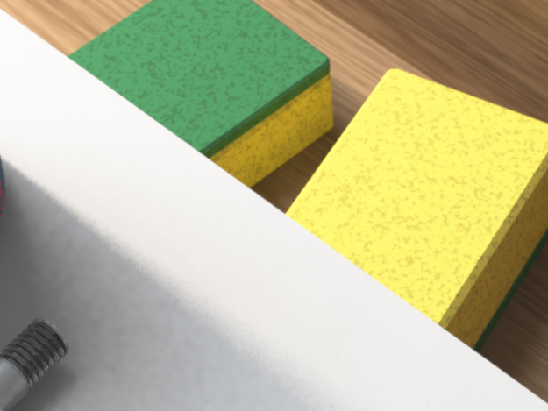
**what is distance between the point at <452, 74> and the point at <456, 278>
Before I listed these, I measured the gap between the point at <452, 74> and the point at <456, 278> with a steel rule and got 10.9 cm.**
10.9 cm

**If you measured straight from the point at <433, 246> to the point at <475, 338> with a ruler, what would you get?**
3.3 cm

